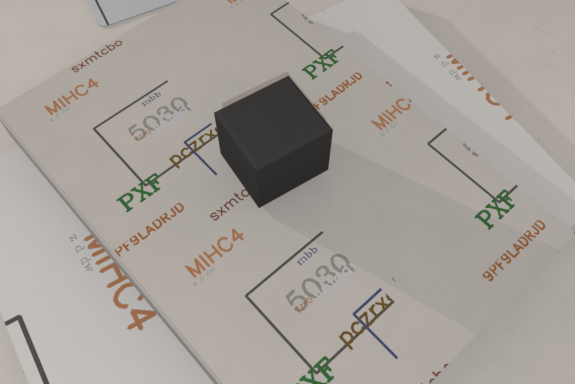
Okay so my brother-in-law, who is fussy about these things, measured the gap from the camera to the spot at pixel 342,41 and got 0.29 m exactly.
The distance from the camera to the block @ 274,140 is 0.207 m.
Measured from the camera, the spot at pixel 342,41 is 0.29 m away.
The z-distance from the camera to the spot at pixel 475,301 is 0.21 m.
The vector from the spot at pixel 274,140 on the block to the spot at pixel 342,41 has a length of 0.104 m.
